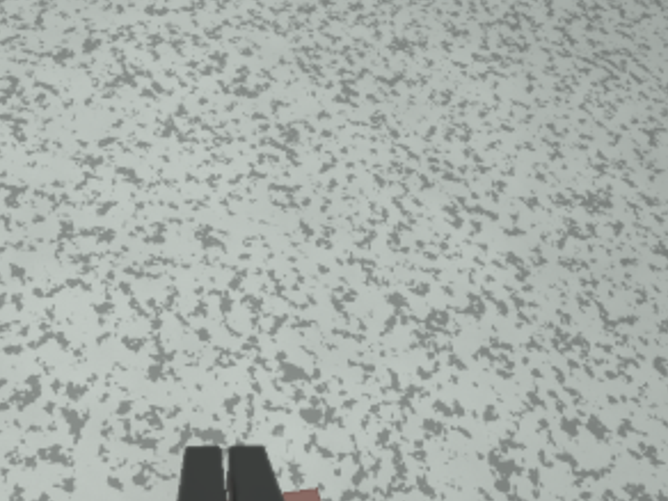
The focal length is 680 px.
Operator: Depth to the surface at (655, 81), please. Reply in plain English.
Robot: The surface at (655, 81) sits about 53.3 cm away.
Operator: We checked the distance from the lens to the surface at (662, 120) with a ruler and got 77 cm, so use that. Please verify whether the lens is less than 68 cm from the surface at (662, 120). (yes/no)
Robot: no
